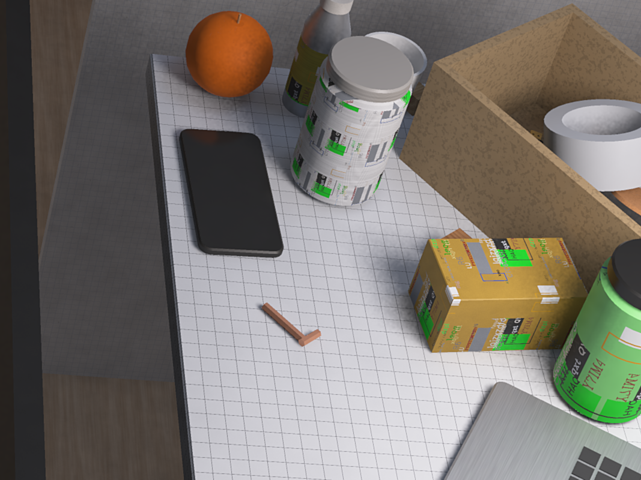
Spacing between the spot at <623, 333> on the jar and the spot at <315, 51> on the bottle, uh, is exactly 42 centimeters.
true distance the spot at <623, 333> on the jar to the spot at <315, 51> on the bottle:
42 centimeters
